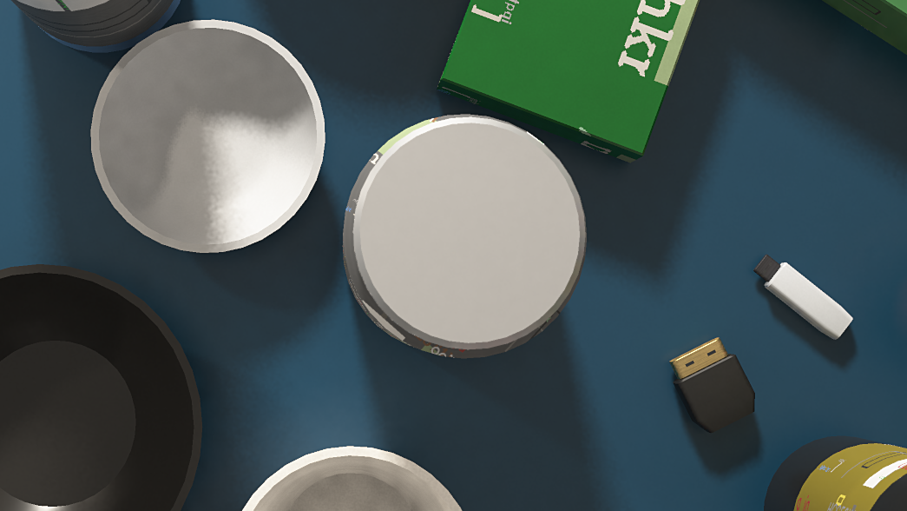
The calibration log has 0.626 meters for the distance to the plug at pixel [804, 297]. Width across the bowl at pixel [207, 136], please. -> The true width of the bowl at pixel [207, 136] is 0.085 meters.
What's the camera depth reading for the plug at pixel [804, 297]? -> Seen from the camera, the plug at pixel [804, 297] lies at a depth of 0.626 meters.
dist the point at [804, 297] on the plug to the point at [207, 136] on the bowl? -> Taking depth into account, the point at [804, 297] on the plug and the point at [207, 136] on the bowl are 0.232 meters apart.
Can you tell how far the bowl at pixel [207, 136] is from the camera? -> The distance between the lens and the bowl at pixel [207, 136] is 0.635 meters.
